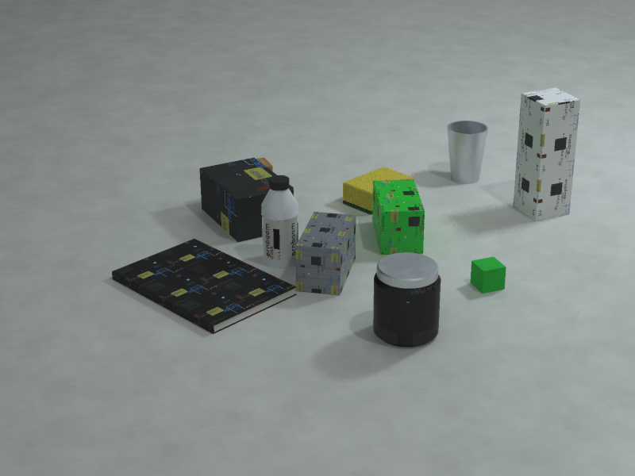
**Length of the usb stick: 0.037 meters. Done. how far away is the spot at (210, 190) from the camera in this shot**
1.93 meters

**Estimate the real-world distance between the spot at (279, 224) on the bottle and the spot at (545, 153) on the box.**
0.46 meters

